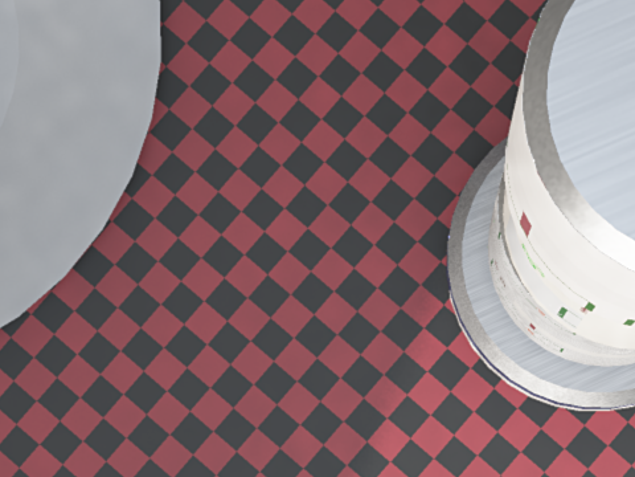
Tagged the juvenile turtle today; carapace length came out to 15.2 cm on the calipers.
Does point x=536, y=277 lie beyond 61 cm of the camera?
yes

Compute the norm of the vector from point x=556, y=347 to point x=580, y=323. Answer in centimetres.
approximately 12.9 cm

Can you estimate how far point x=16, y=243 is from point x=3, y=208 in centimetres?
approximately 1.2 cm

